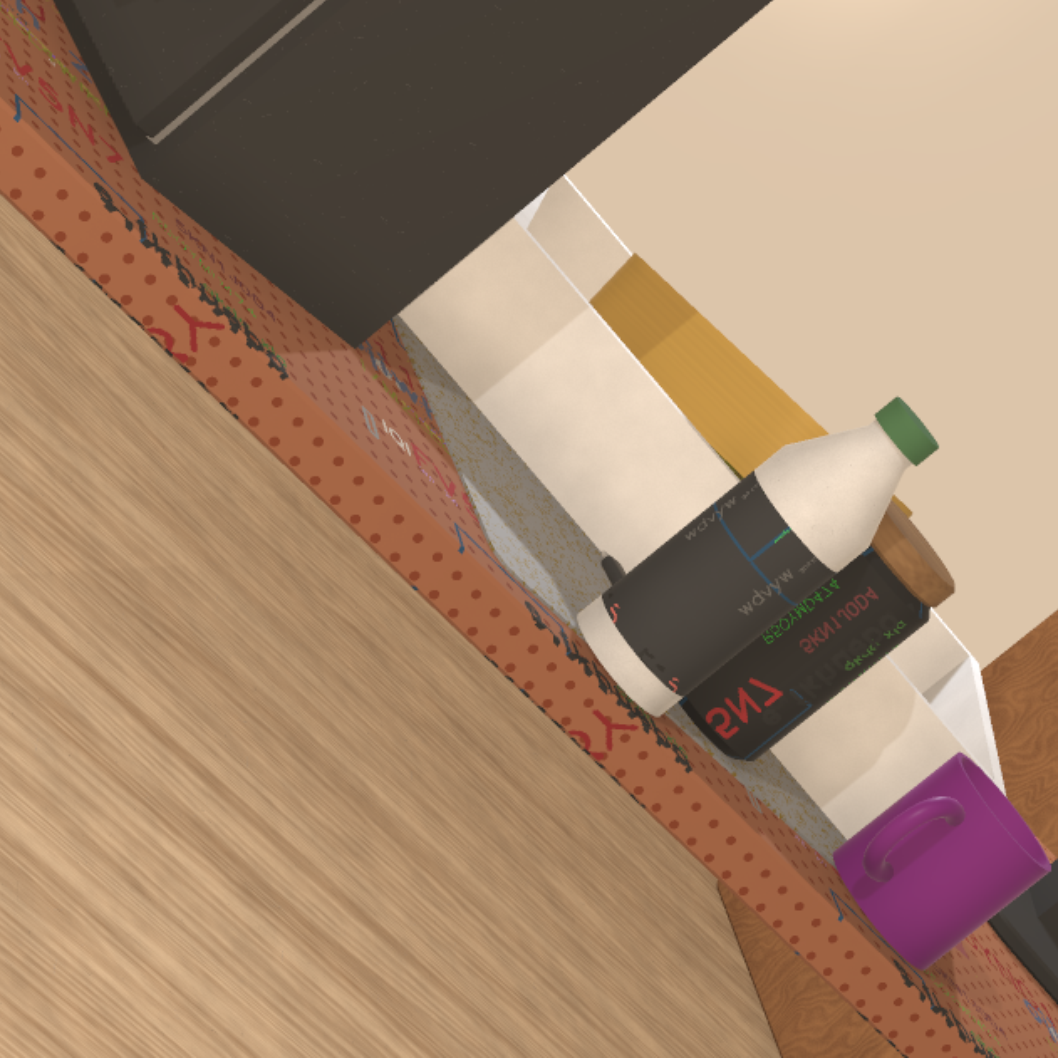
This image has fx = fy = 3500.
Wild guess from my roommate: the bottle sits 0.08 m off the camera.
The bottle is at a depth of 1.56 m.
